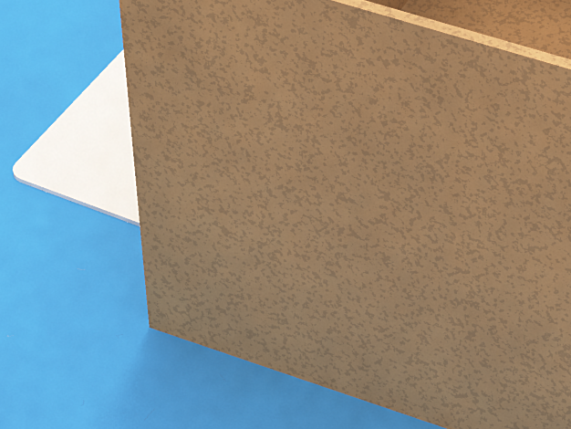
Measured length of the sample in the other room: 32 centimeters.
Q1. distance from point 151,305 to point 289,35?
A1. 20 centimeters.

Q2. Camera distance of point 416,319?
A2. 132 centimeters.

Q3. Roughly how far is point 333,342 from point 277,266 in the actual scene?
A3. 4 centimeters.

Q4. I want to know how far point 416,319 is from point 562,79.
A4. 17 centimeters.

